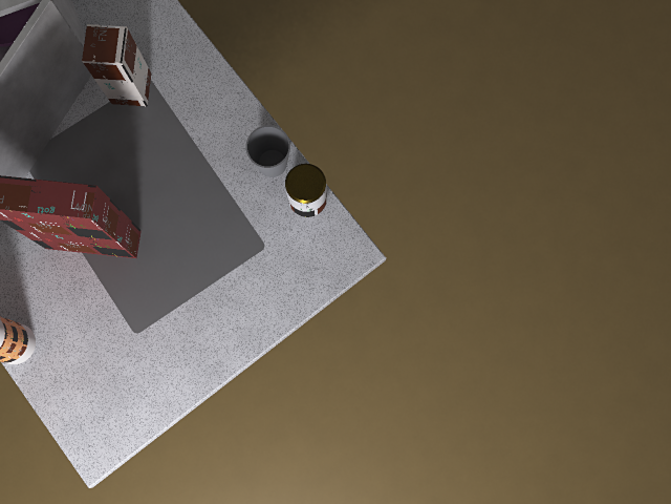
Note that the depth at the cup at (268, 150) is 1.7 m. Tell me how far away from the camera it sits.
1.7 m
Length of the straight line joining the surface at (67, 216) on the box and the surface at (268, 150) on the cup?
About 0.47 m
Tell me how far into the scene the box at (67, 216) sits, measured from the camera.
About 1.36 m
